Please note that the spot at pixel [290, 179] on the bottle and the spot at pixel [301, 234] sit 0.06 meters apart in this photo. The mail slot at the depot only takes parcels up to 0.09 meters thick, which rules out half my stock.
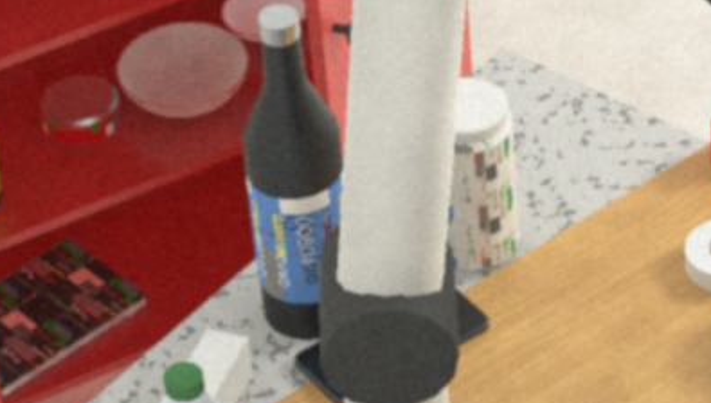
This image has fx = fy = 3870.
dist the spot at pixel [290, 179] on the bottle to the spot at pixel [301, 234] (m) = 0.06
